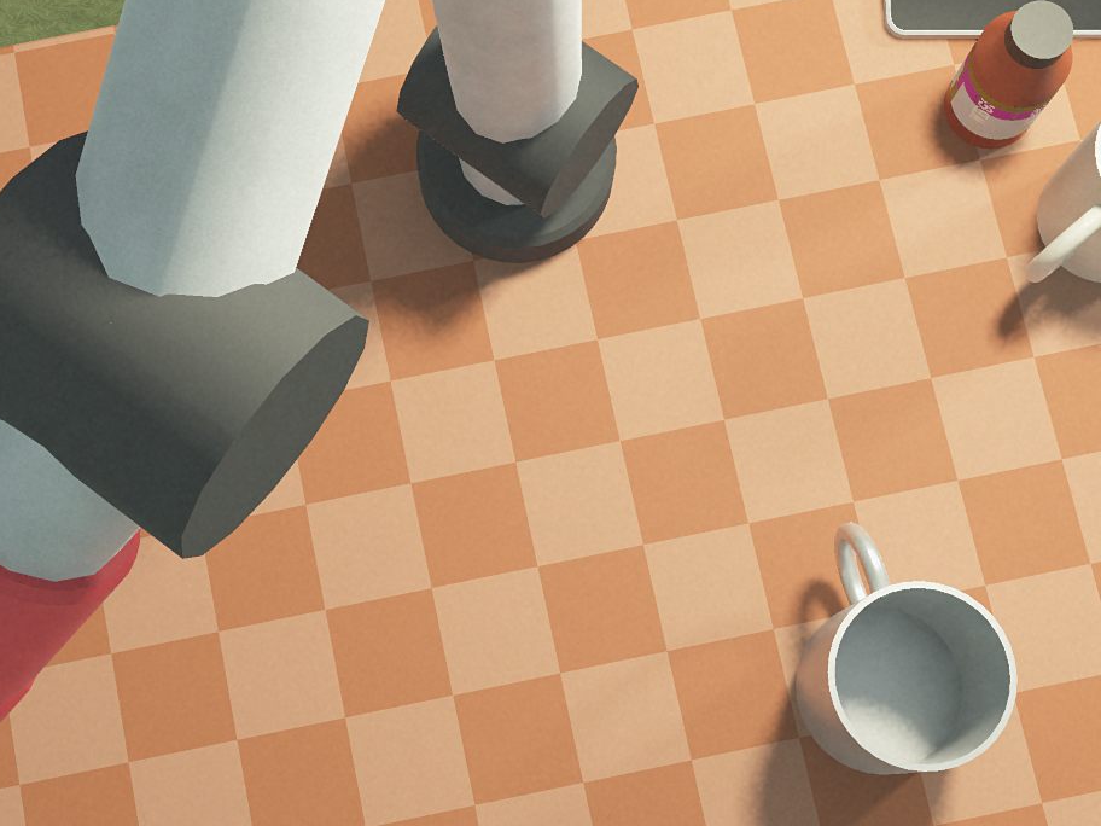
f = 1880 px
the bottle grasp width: 0.05 meters.
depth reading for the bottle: 0.92 meters.
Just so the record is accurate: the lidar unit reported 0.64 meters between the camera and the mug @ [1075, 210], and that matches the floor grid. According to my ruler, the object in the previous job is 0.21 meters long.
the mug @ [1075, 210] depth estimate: 0.64 meters.
